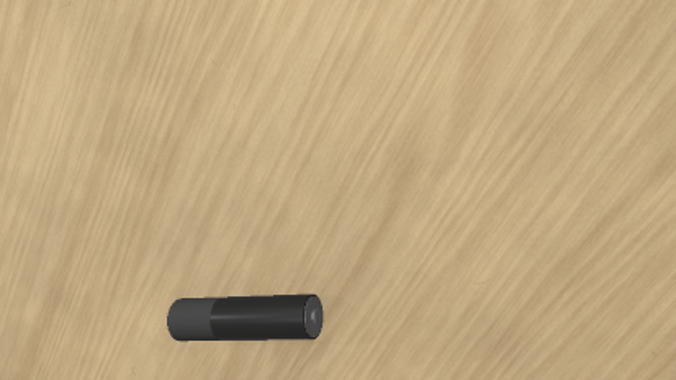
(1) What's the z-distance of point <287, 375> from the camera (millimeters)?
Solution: 207 mm.
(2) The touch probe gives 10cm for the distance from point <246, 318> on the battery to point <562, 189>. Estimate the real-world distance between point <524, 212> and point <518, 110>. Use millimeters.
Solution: 27 mm.
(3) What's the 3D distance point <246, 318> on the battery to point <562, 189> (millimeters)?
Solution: 100 mm.
